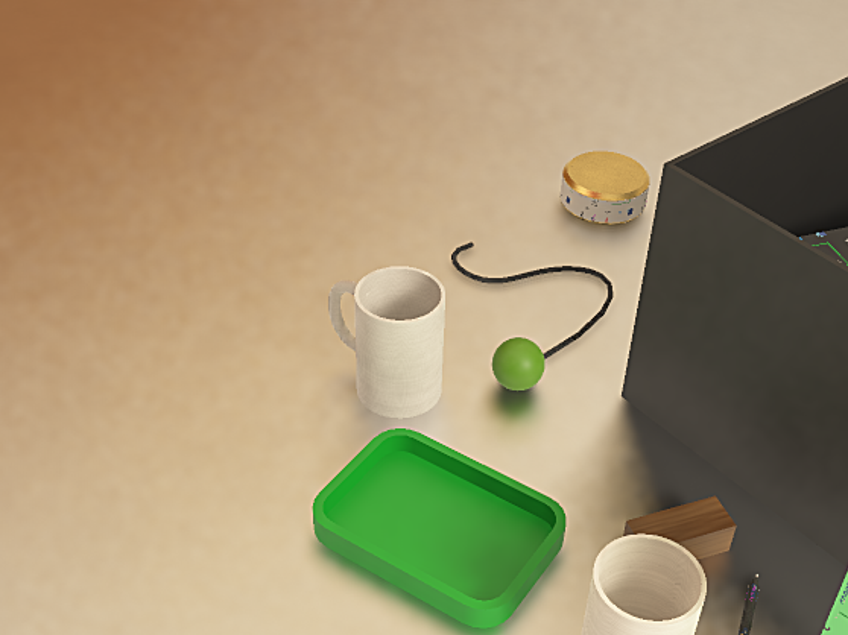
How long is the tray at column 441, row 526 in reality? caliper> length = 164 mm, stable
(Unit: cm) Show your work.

True size = 16.4 cm (from the question)
There's nothing to calculate: the length is 16.4 cm.
